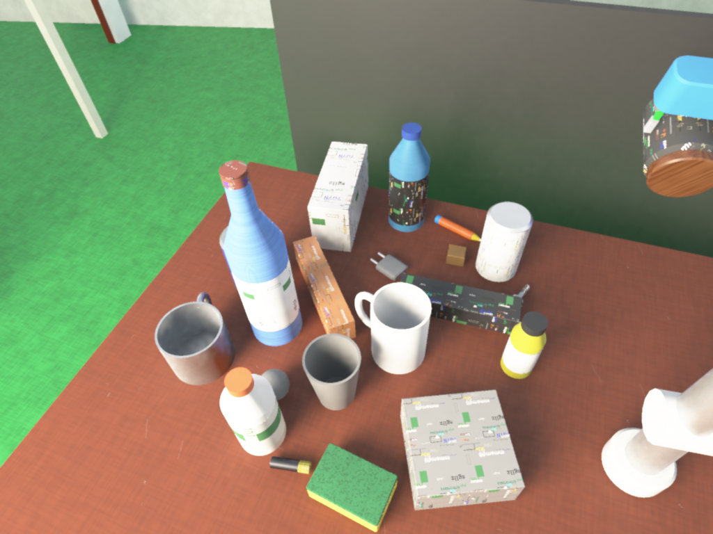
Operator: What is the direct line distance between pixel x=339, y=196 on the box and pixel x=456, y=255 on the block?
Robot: The vector from pixel x=339, y=196 on the box to pixel x=456, y=255 on the block has a length of 21.7 centimeters.
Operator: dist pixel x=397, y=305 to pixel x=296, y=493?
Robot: Between pixel x=397, y=305 and pixel x=296, y=493, the distance is 27.6 centimeters.
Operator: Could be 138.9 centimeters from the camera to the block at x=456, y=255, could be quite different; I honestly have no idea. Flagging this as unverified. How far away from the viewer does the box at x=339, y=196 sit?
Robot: The distance between the lens and the box at x=339, y=196 is 78.6 centimeters.
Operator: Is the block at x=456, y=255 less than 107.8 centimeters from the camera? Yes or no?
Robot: Yes
